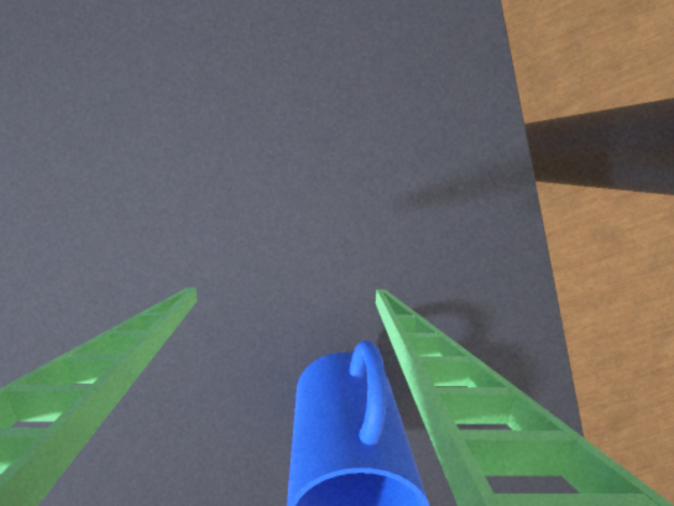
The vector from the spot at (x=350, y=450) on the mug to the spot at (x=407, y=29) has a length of 9 inches.
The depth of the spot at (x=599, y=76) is 34 inches.
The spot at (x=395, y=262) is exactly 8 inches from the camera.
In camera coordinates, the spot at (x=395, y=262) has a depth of 8 inches.
